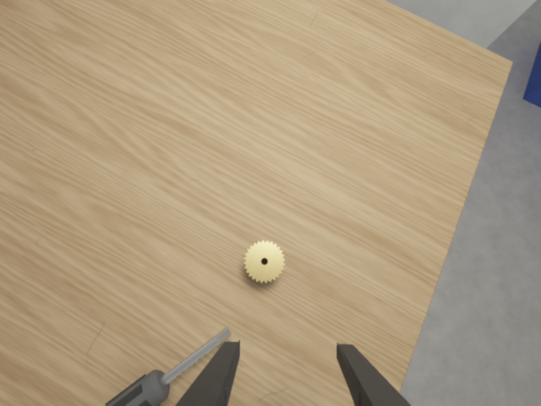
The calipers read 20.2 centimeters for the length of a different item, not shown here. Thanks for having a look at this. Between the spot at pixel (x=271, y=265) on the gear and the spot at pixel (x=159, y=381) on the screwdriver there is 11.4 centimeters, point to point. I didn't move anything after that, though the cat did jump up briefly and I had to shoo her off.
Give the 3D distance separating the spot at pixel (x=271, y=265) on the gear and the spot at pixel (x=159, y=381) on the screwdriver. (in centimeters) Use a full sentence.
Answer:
The direct distance between the spot at pixel (x=271, y=265) on the gear and the spot at pixel (x=159, y=381) on the screwdriver works out to 11.4 centimeters.
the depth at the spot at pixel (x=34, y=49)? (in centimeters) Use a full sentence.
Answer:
The range from the camera to the spot at pixel (x=34, y=49) is 26.4 centimeters.
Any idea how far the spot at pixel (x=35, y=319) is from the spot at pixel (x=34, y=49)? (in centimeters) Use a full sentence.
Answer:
Measured point to point, the spot at pixel (x=35, y=319) and the spot at pixel (x=34, y=49) are 26.7 centimeters apart.
